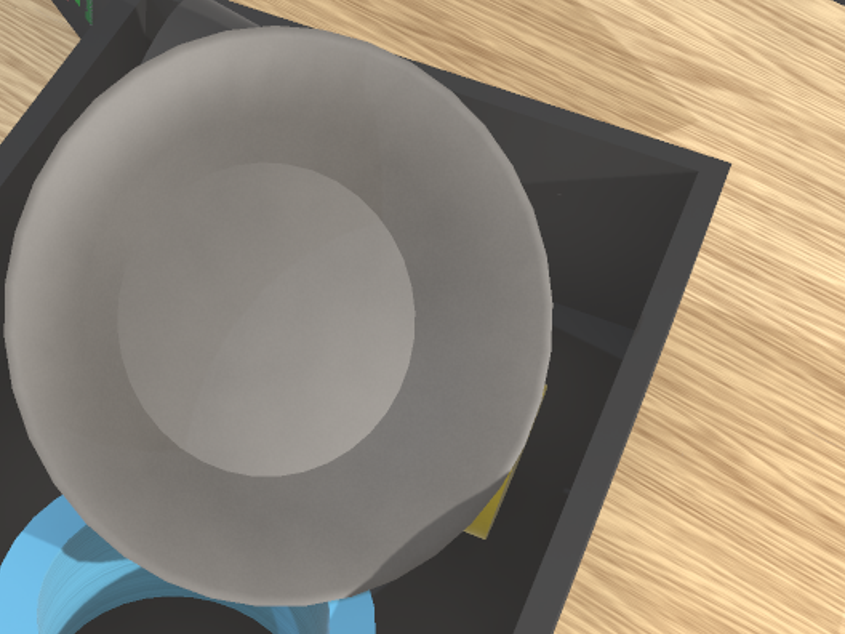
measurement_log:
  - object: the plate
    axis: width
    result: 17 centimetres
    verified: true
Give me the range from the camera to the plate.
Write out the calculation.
Real span = 17.0 cm (your figure)
Edge pixels: (5, 316), (551, 316)
Apparent span = 551 - 5 = 546 px
Focal length ≈ 1870 px
Depth = focal length × real span / apparent span = 1870 × 17.0 / 546 = 58.2 cm
